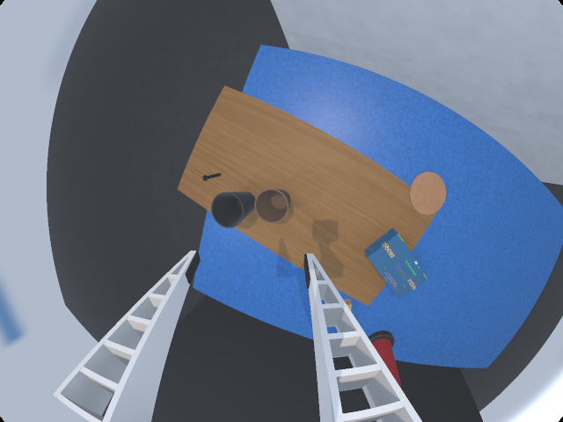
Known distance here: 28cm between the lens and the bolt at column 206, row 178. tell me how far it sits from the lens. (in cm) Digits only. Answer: 28
